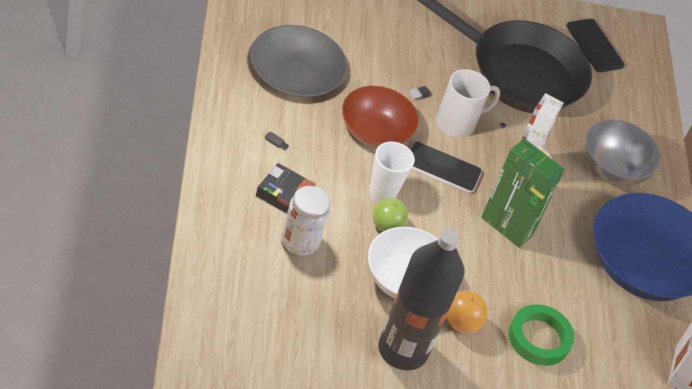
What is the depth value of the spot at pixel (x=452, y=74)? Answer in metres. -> 2.8 m.
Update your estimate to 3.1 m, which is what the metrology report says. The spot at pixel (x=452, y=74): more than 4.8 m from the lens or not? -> No.
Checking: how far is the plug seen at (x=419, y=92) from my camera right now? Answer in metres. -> 3.2 m.
